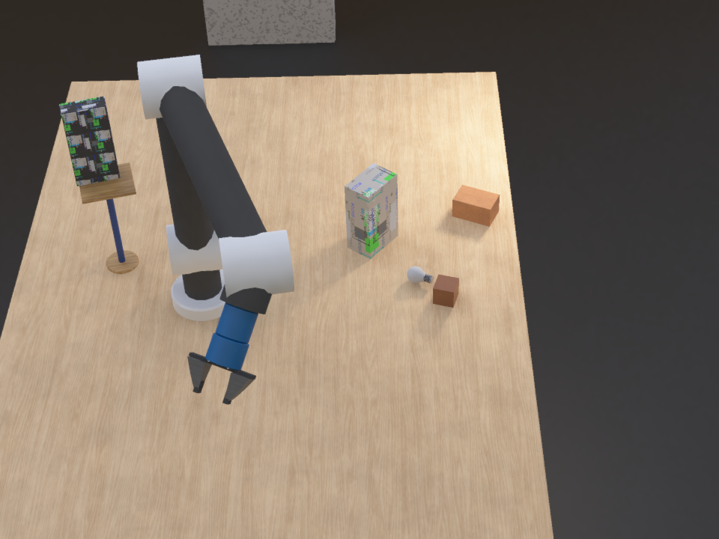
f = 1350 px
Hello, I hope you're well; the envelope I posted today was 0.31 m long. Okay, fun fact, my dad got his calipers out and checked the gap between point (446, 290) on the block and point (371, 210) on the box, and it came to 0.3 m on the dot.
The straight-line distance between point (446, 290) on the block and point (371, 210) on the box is 0.3 m.
